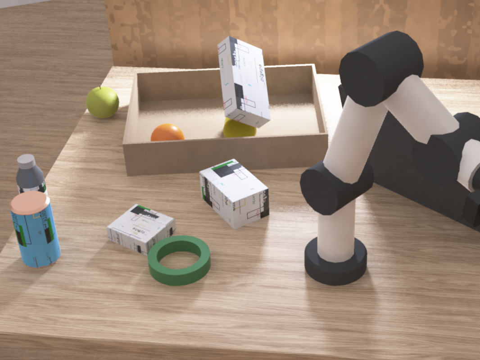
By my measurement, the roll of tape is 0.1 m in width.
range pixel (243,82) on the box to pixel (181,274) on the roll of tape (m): 0.5
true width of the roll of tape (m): 0.1
